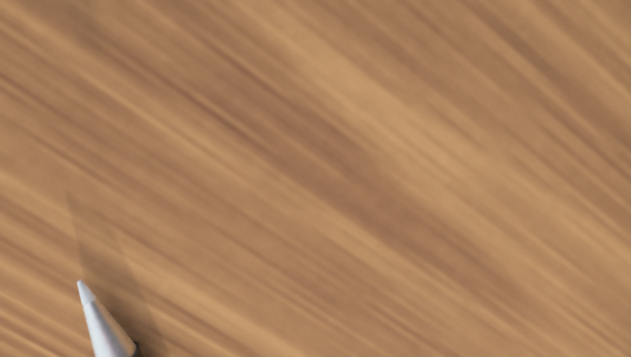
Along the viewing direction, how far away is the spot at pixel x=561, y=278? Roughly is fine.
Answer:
15 centimetres
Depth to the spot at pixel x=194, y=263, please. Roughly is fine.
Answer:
14 centimetres
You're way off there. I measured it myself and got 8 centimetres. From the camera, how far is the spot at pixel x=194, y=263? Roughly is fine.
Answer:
8 centimetres
